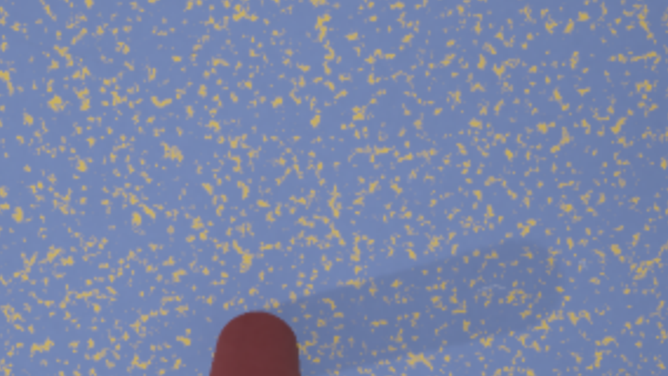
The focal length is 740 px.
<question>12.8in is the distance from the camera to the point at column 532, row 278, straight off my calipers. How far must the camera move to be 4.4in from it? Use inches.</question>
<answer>8.4in</answer>
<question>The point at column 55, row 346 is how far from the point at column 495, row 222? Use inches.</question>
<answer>approx. 7.8in</answer>
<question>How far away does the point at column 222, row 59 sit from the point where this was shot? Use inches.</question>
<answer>approx. 11.9in</answer>
